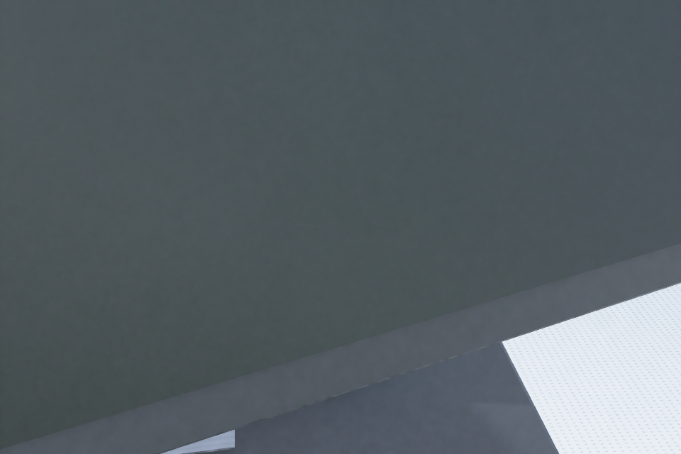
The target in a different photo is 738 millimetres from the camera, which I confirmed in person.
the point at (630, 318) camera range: 2401 millimetres
